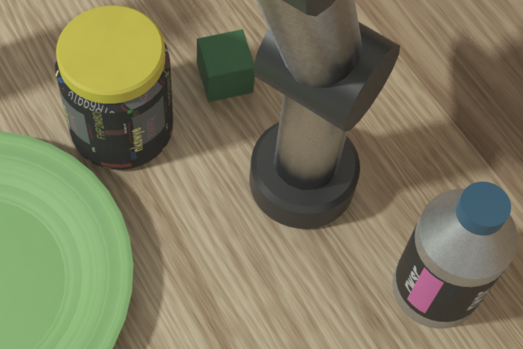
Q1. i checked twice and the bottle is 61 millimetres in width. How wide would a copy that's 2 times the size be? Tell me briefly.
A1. Going by the figure you gave, it's 122 millimetres.

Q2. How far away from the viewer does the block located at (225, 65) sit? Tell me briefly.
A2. Depth: 745 millimetres.

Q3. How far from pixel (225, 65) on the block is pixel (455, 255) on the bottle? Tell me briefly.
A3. 244 millimetres

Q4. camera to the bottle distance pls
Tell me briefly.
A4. Depth: 593 millimetres.

